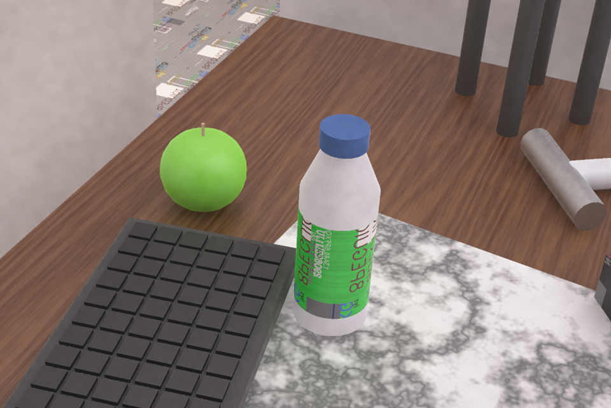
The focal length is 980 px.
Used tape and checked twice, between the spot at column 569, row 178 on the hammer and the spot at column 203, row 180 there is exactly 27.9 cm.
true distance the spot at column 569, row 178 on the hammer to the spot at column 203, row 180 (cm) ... 27.9
